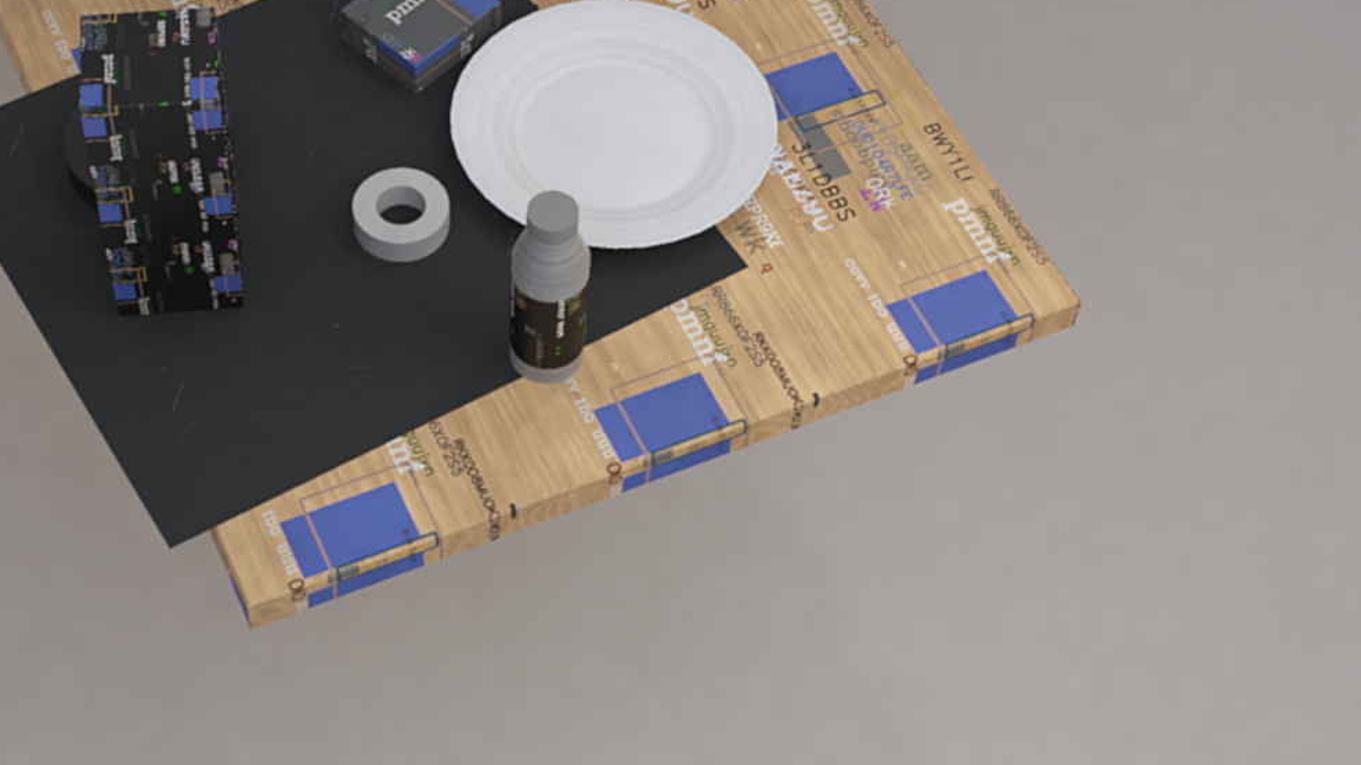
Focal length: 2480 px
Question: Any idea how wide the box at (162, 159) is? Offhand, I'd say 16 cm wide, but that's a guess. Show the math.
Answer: Distance from the camera ≈ 142.1 cm
Opposite edges: (91, 170), (231, 153)
Size in pixels = sqrt((231 - 91)^2 + (170 - 153)^2) = 141 px
Real size = distance from the camera * size in pixels / focal length = 142.1 * 141 / 2480 = 8.1 cm
